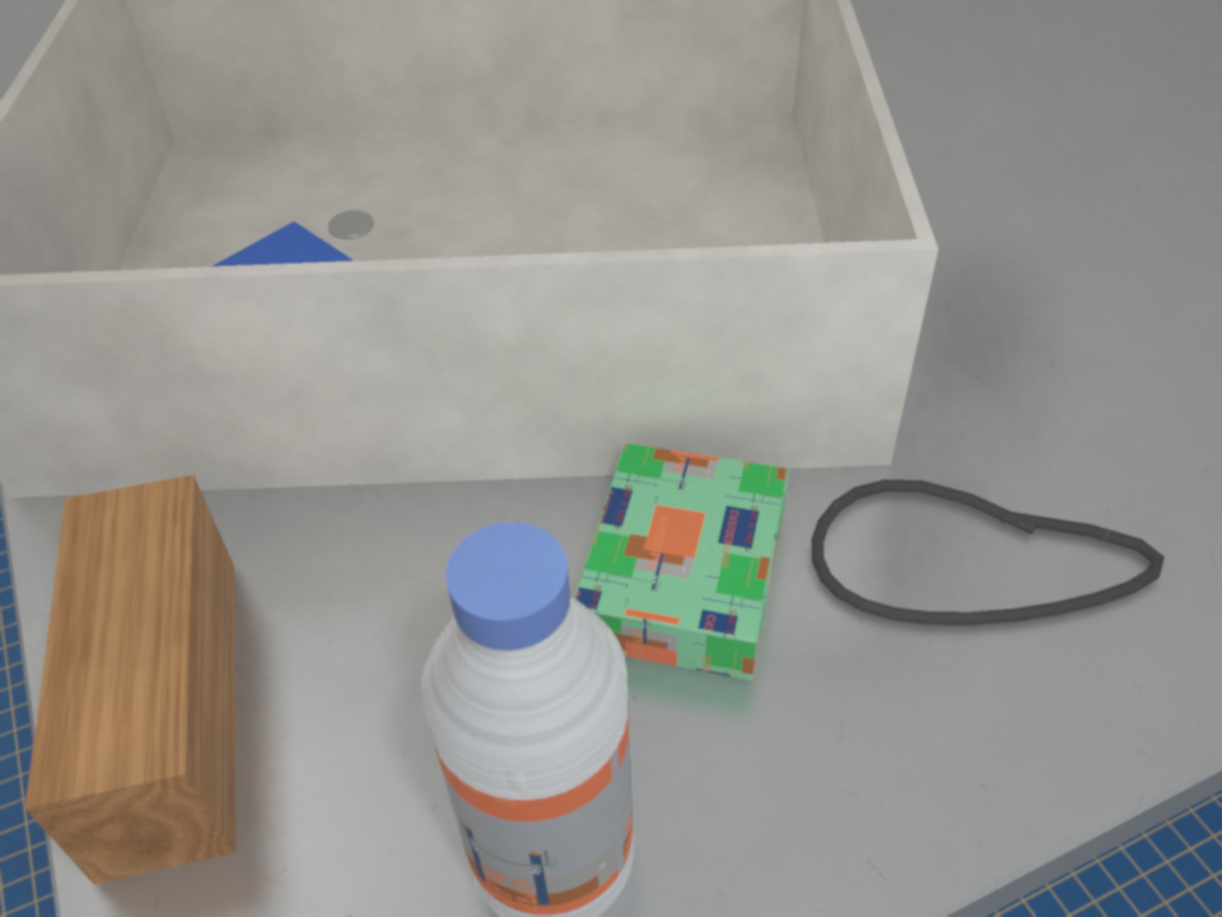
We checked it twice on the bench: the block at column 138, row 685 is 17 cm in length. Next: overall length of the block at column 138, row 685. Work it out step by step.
Real span ≈ 17.0 cm (your figure)
So the length is 17.0 cm.
